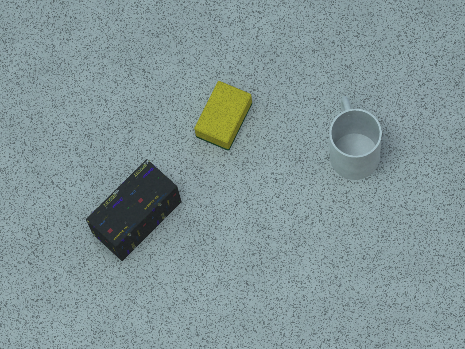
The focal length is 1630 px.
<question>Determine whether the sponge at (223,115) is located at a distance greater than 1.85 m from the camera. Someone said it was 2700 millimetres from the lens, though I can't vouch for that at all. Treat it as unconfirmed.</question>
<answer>Yes</answer>
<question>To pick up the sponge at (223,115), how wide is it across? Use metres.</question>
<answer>0.06</answer>
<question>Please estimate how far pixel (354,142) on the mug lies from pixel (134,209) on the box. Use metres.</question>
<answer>0.36</answer>
